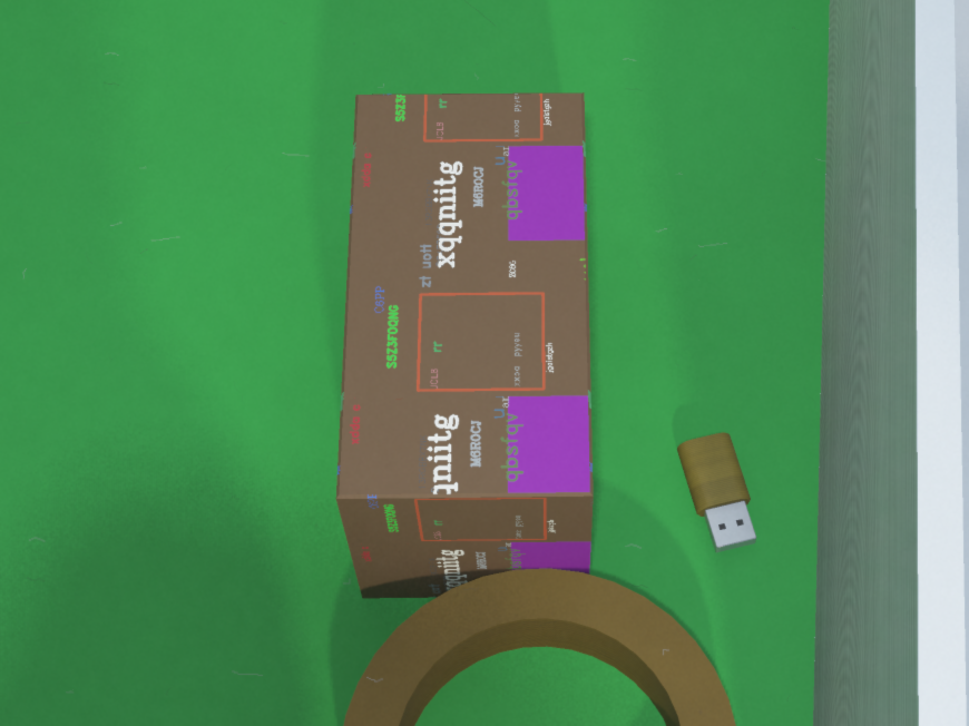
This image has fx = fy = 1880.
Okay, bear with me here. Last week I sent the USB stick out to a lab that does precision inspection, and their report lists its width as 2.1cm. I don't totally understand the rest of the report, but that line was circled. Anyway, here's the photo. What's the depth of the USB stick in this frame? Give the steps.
True span = 2.1 cm, as given
Endpoints: (692, 501), (745, 484)
Span in pixels = sqrt((745 - 692)^2 + (501 - 484)^2) = 56 px
Distance from the camera = focal length * true span / span in pixels = 1880 * 2.1 / 56 = 70.5 cm
